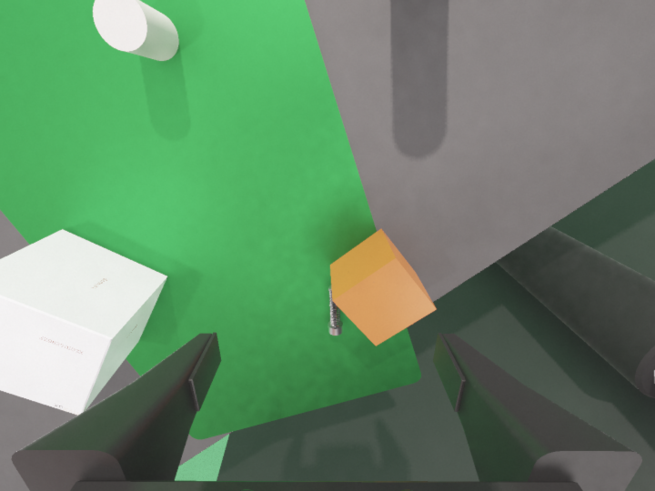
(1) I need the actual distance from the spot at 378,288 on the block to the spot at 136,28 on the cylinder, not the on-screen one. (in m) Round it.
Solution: 0.18 m.
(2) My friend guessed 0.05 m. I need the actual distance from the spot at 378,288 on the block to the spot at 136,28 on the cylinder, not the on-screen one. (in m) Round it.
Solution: 0.18 m.
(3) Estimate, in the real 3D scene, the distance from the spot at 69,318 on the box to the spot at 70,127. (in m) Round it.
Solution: 0.12 m.
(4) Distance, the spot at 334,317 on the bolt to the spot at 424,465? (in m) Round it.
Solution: 0.32 m.
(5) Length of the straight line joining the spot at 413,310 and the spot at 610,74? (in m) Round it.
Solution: 0.19 m.
